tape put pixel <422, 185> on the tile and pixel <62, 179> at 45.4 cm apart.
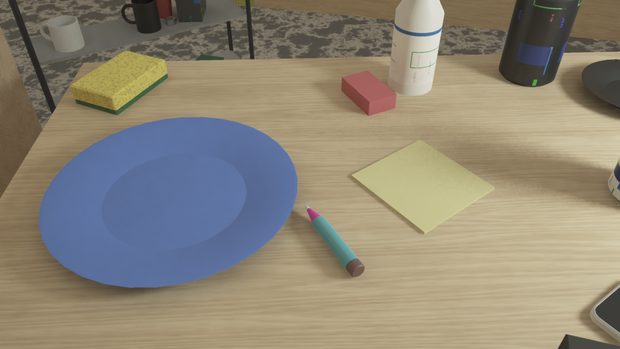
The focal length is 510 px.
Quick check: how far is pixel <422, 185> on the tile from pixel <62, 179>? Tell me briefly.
It's 45.4 cm, as stated.
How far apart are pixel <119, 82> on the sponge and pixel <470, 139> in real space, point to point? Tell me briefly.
I get 53.7 cm.
